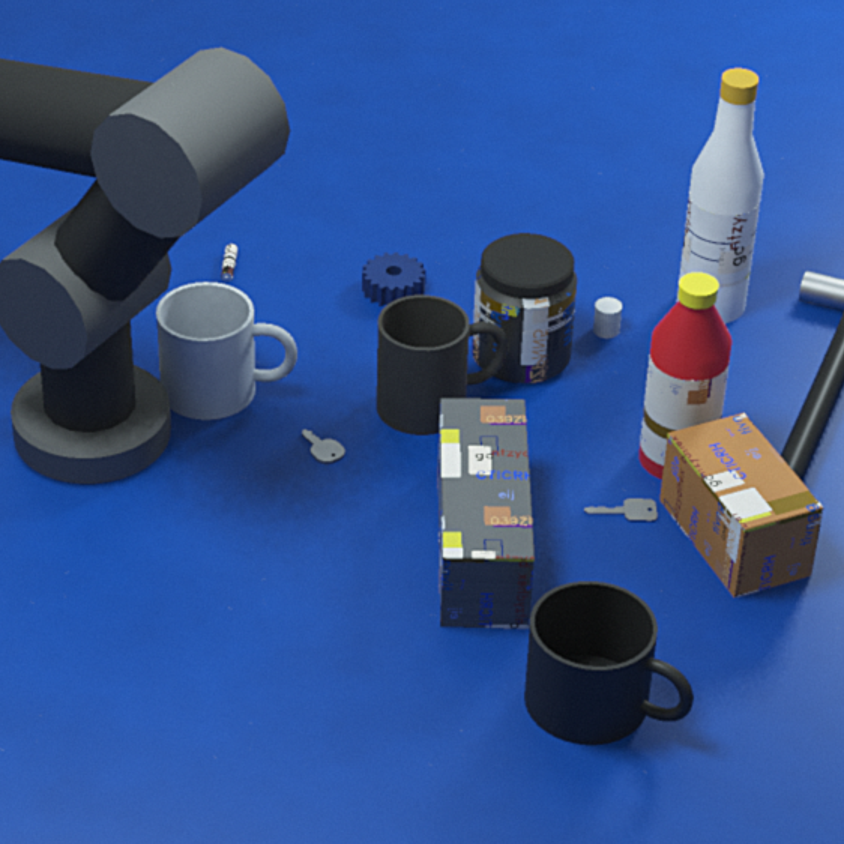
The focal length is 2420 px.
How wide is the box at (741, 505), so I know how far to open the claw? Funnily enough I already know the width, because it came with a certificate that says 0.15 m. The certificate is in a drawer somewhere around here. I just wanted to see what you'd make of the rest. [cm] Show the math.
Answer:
Real size: about 15.0 cm (from the question)
Answer: 15.0 cm
